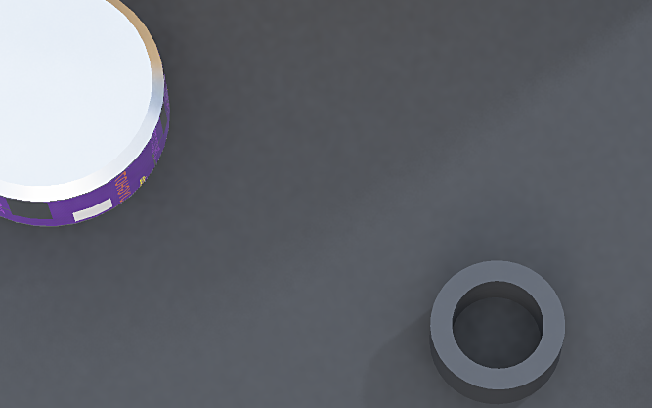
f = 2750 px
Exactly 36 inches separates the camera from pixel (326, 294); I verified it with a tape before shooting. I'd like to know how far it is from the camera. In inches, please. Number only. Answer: 36
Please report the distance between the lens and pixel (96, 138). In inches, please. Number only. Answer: 35.4
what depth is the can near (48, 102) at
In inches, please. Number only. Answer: 35.6
